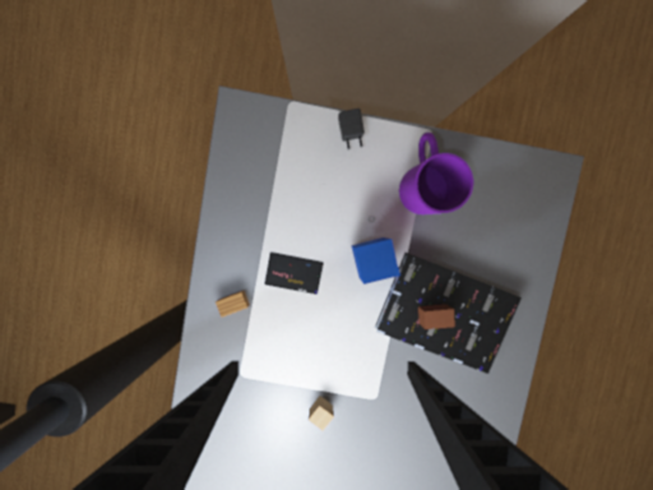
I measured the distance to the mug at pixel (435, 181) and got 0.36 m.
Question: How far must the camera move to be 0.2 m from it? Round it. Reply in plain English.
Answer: That comes to 0.16 m.

